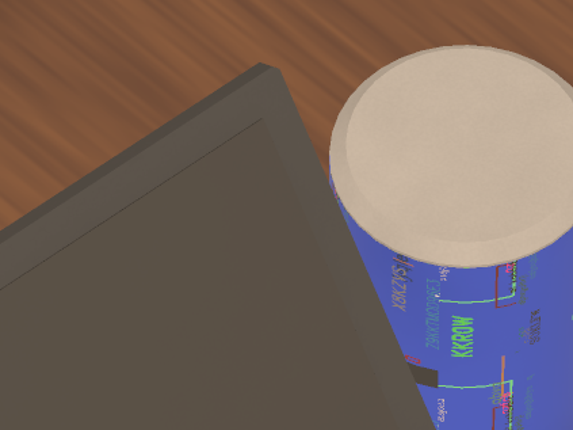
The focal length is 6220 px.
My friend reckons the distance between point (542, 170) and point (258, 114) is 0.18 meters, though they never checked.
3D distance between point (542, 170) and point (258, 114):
0.09 meters
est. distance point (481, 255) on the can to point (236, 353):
0.07 meters
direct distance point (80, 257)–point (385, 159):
0.11 meters
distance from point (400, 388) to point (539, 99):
0.08 meters
